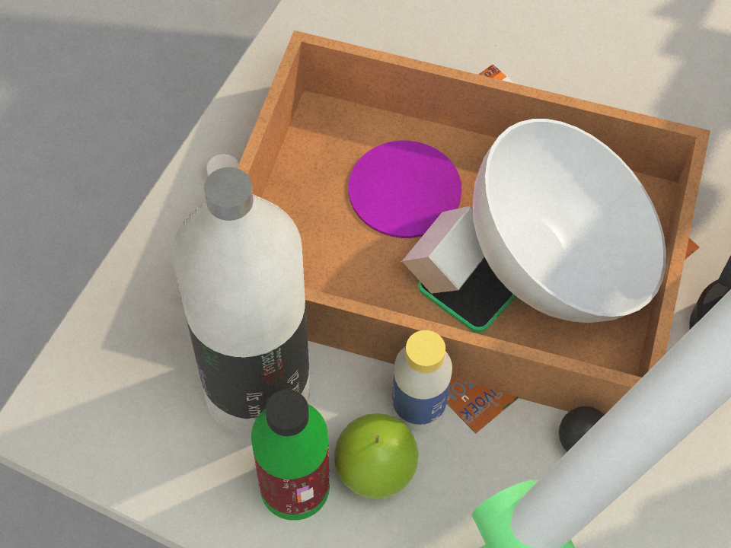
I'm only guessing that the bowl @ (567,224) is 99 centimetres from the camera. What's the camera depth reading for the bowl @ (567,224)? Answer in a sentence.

The z-distance from the camera to the bowl @ (567,224) is 113.4 centimetres.

